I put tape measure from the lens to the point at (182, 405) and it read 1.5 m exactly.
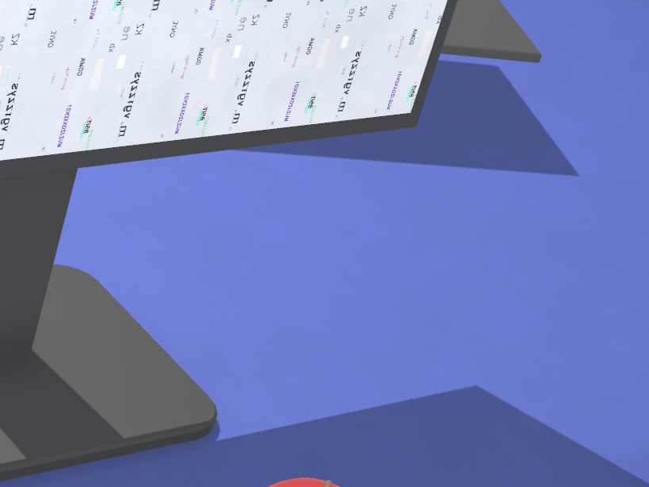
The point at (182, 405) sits 1.5 m from the camera.
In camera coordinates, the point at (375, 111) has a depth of 1.56 m.
